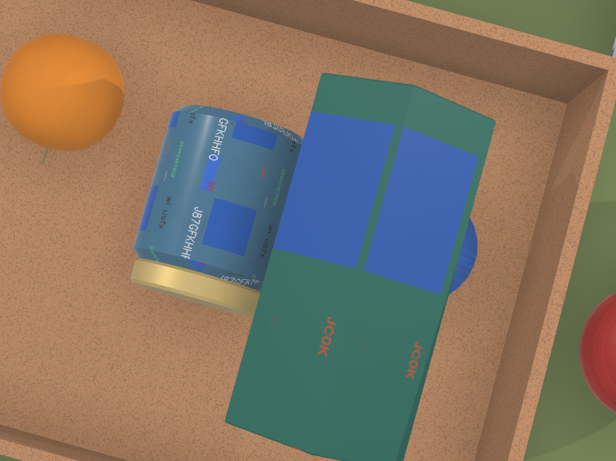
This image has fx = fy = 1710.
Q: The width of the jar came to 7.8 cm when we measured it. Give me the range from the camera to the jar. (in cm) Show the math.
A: Actual size = 7.8 cm (given)
Endpoints: (150, 189), (278, 225)
Size in pixels = sqrt((278 - 150)^2 + (225 - 189)^2) = 133 px
Distance = focal length * actual size / size in pixels = 1710 * 7.8 / 133 = 100.3 cm
